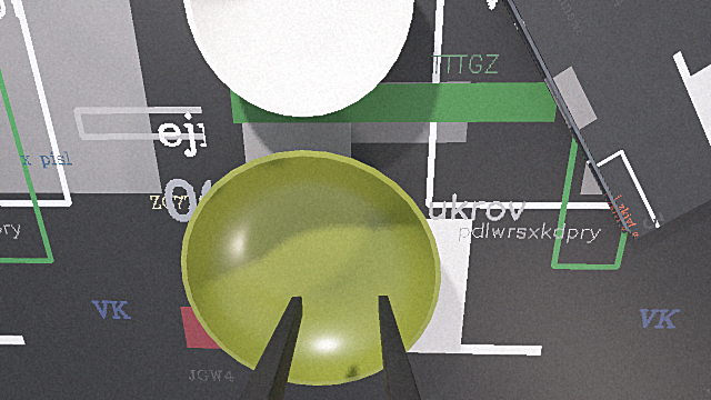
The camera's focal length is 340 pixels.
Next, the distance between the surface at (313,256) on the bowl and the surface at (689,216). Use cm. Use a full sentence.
From the surface at (313,256) on the bowl to the surface at (689,216) it is 24.1 centimetres.
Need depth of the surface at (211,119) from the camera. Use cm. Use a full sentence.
In camera coordinates, the surface at (211,119) has a depth of 20.9 centimetres.
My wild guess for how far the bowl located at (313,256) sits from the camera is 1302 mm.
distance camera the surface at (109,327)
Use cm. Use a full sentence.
Measured from the camera, the surface at (109,327) is 25.5 centimetres away.
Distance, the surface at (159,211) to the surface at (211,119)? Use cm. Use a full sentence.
Between the surface at (159,211) and the surface at (211,119), the distance is 7.4 centimetres.
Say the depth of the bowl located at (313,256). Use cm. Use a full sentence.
The bowl located at (313,256) has a depth from the camera of 22.8 centimetres.
